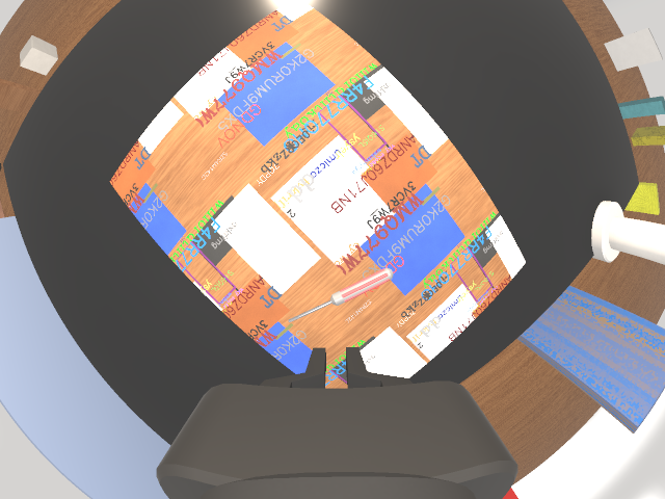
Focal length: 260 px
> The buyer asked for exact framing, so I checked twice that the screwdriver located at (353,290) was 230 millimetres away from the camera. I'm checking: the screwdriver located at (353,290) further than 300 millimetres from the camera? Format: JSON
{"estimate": false}
